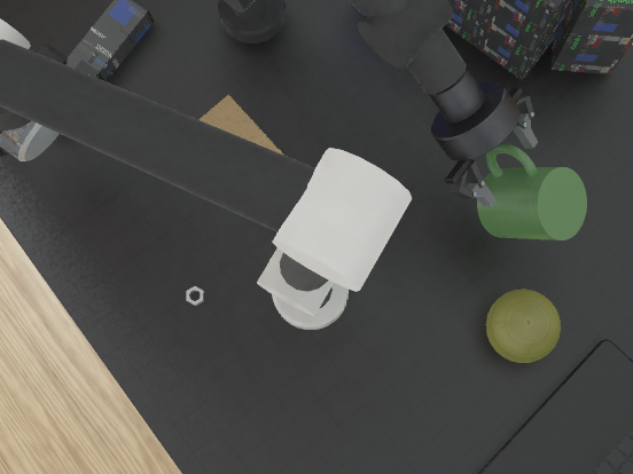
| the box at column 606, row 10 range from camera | 44 inches |
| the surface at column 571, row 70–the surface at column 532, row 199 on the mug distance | 12.2 inches |
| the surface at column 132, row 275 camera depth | 50.2 inches |
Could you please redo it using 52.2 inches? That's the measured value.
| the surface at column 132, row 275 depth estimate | 52.2 inches |
